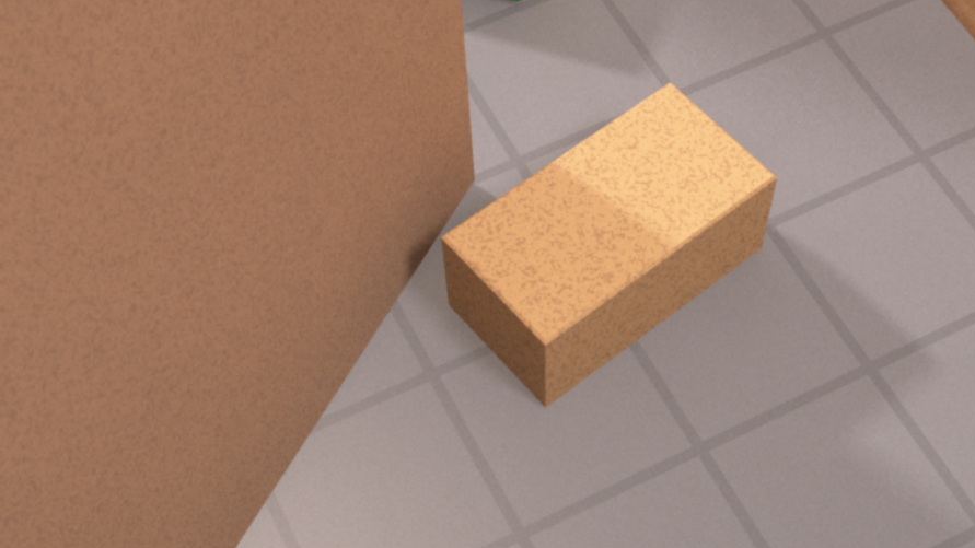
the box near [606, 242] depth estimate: 37.7cm
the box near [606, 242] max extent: 8.5cm
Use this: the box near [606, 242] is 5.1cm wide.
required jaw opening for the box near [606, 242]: 5.1cm
